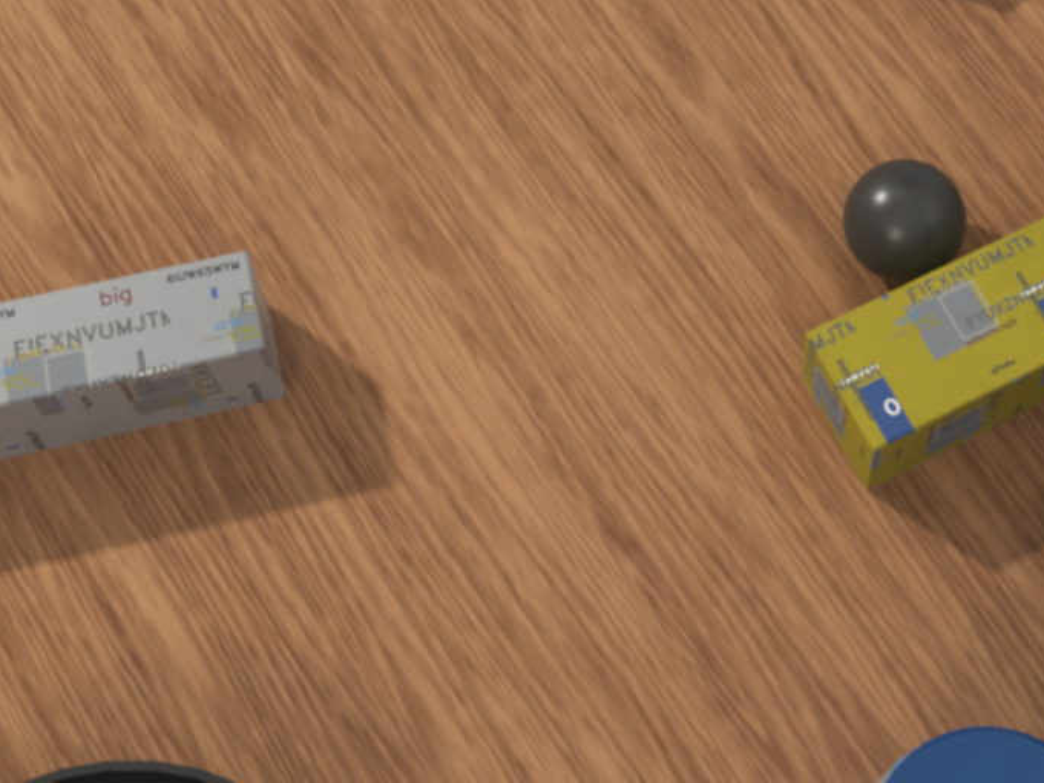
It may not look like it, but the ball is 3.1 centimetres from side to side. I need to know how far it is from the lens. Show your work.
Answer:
True span ≈ 3.1 cm (as stated)
Edges: (848, 246), (958, 191)
Span in the image = √((958 - 848)² + (246 - 191)²) = 123 px
Focal length ≈ 2550 px
Depth = focal length · true span / span in the image = 2550 · 3.1 / 123 = 64.3 cm
